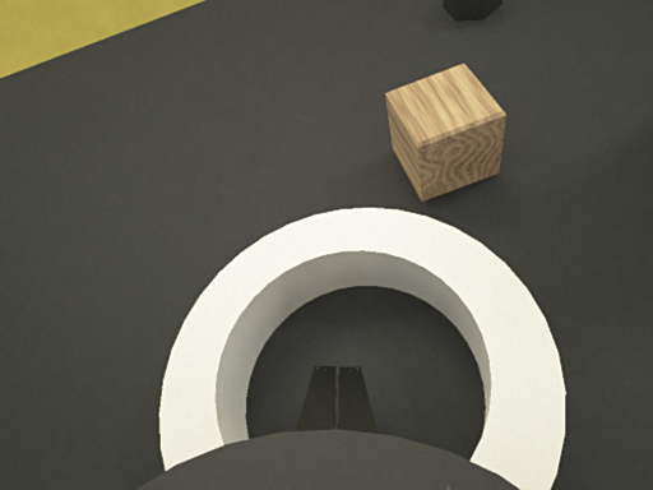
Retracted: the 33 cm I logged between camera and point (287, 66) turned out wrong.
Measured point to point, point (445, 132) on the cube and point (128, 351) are 14 cm apart.
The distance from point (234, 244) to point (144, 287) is 4 cm.
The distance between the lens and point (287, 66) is 24.9 cm.
